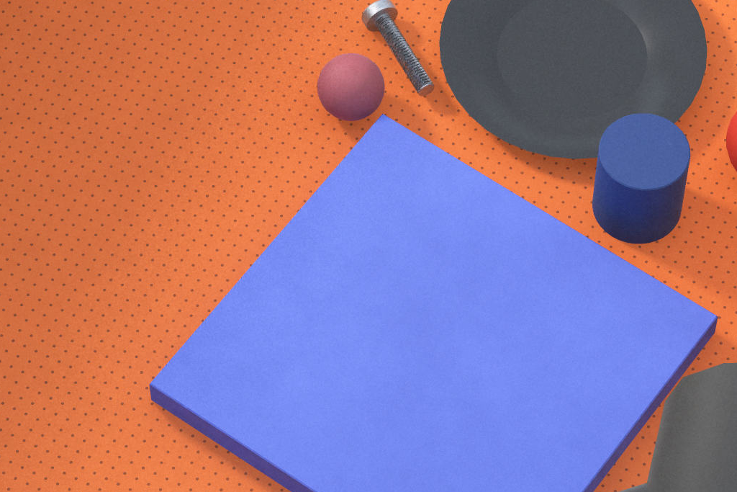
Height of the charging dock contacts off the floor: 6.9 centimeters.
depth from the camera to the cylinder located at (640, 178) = 190 centimeters
